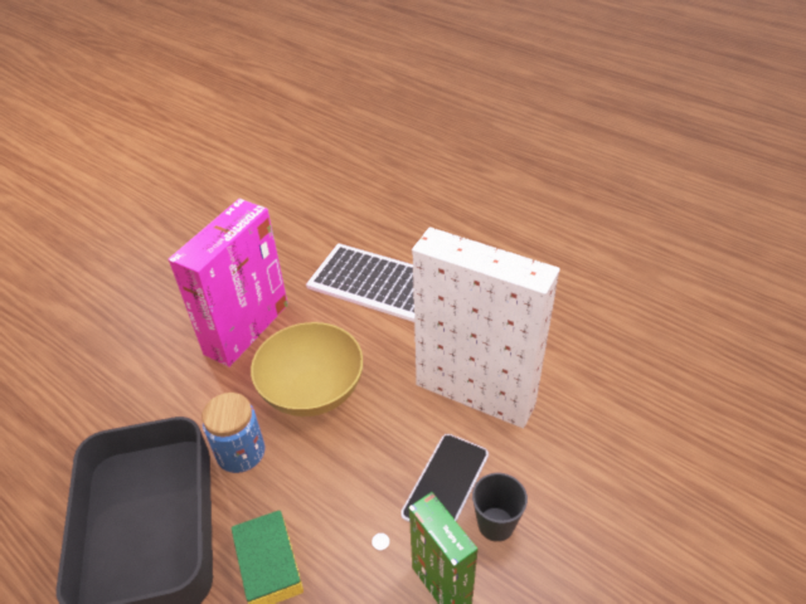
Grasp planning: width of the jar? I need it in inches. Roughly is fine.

3 inches.

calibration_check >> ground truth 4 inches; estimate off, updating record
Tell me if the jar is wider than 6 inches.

No.

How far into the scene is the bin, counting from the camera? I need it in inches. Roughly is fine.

57 inches.

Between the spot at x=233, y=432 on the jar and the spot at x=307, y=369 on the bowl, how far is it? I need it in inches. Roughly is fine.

13 inches.

